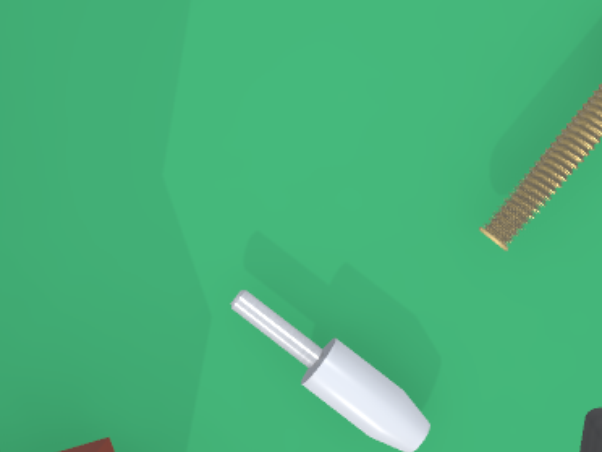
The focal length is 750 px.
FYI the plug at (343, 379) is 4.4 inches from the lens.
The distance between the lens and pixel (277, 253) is 4.7 inches.
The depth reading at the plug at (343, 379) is 4.4 inches.
